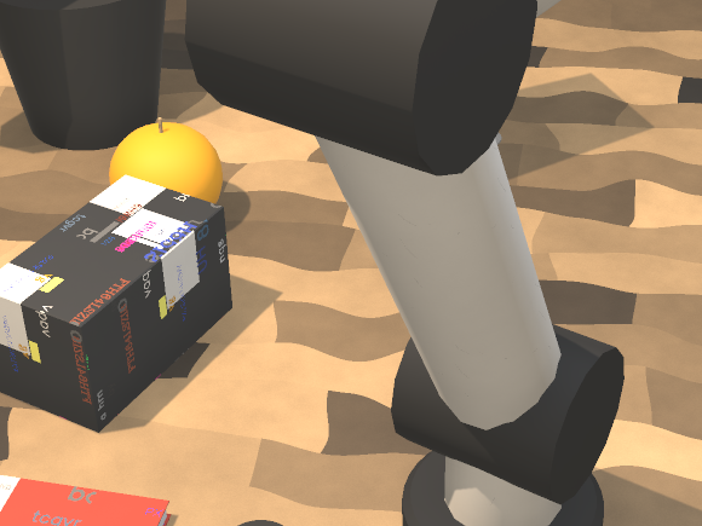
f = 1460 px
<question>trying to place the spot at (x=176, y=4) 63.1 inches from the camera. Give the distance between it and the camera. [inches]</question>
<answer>49.4 inches.</answer>
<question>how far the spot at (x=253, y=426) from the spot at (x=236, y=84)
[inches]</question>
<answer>15.4 inches.</answer>
